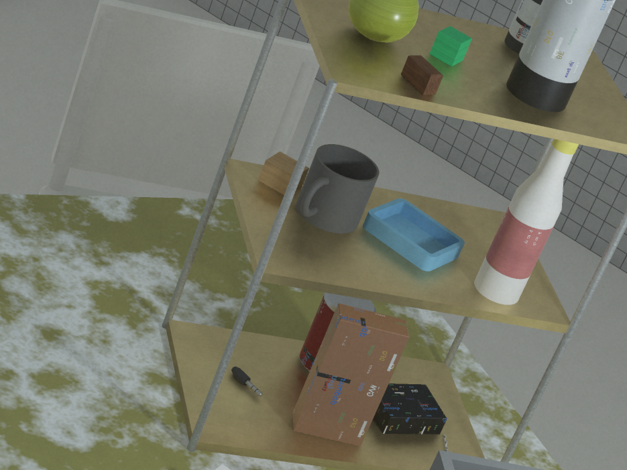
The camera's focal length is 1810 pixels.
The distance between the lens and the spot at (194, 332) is 244 cm.
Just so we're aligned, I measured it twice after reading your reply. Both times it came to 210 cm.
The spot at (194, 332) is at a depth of 210 cm.
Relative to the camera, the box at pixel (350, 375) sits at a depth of 197 cm.
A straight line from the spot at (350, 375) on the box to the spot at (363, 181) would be 22 cm long.
